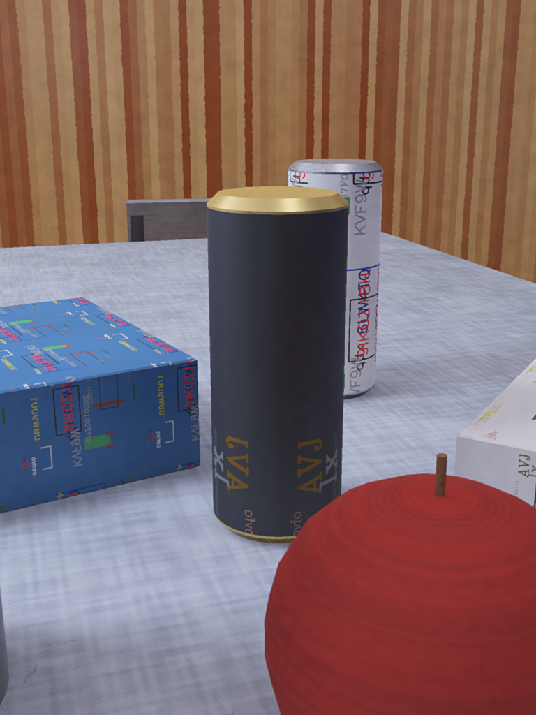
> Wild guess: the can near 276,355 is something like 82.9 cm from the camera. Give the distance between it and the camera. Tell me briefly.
About 31.2 cm.
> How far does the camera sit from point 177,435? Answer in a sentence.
It's 39.8 cm away.
